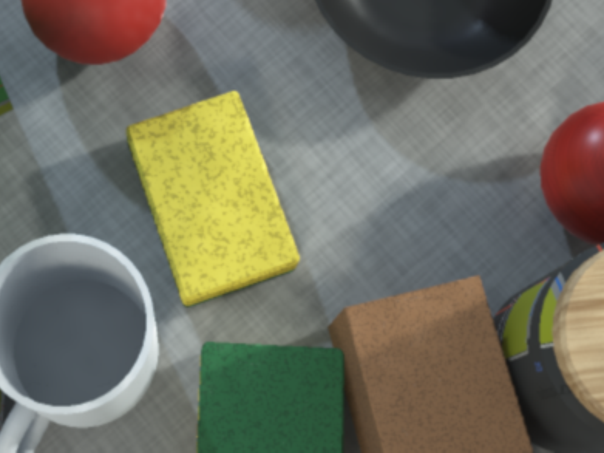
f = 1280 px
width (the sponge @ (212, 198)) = 64 mm
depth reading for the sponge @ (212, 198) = 660 mm
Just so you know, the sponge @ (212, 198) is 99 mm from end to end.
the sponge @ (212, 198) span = 99 mm
